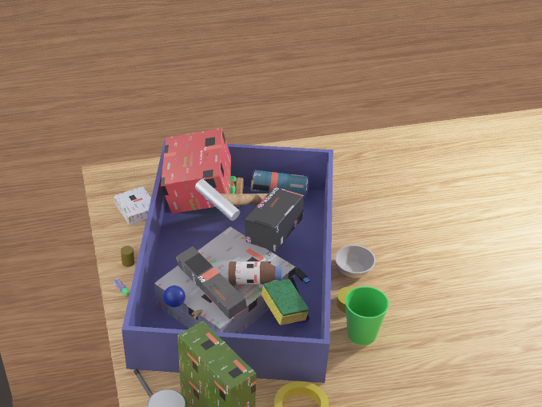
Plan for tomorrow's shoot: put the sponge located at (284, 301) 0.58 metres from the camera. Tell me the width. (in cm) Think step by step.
Distance: about 188.7 cm
Edge pixels: (271, 310), (298, 293)
Size in the image = sqrt((298 - 271)^2 + (310 - 293)^2) = 32 px
Focal length: about 930 px
True size = distance * size in the image / focal length = 188.7 * 32 / 930 = 6.5 cm
